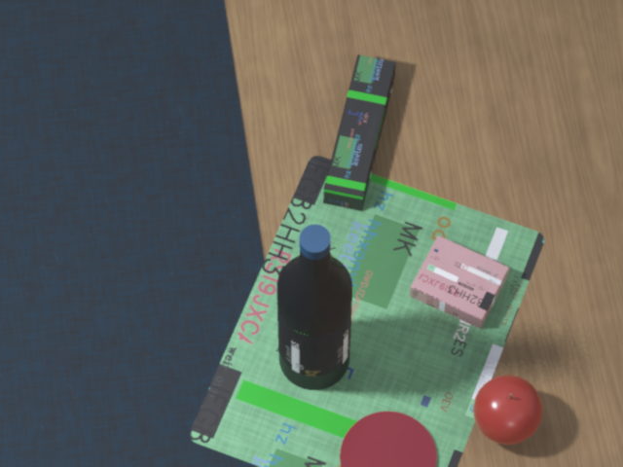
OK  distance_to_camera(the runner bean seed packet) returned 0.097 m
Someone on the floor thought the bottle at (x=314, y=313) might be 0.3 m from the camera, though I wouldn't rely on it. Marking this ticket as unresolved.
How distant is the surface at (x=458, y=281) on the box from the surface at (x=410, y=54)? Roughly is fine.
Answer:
I'd say 0.3 m.
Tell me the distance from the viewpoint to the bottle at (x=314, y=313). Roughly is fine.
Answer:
I'd say 2.5 m.
